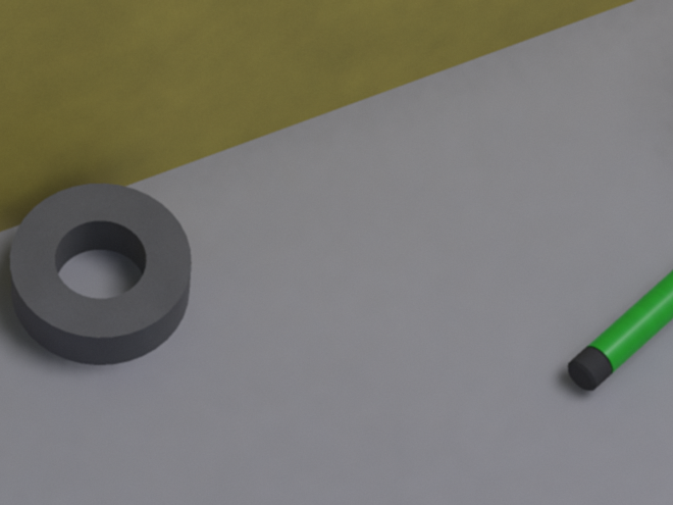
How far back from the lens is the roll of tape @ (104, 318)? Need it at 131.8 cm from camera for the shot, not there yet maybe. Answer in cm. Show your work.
Real size ≈ 6.2 cm
Edge pixels: (10, 274), (190, 274)
Apparent size = 190 - 10 = 180 px
Focal length ≈ 2850 px
Distance = focal length · real size / apparent size = 2850 · 6.2 / 180 = 98.2 cm
